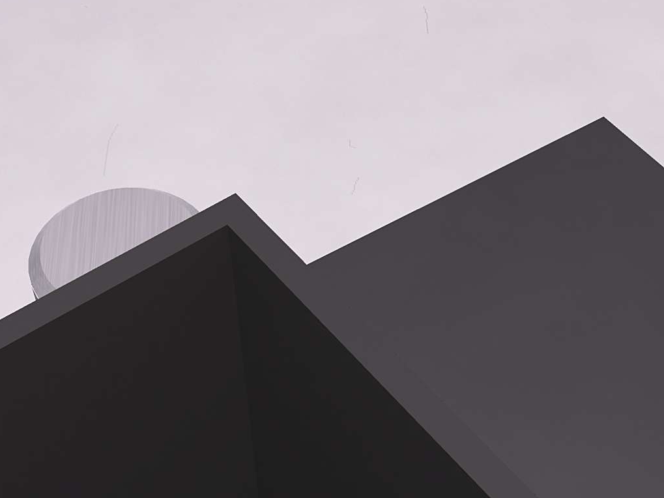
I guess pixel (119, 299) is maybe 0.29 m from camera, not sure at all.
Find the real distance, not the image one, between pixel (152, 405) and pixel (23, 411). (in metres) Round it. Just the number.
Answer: 0.04
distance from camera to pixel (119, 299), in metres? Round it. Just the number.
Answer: 0.31
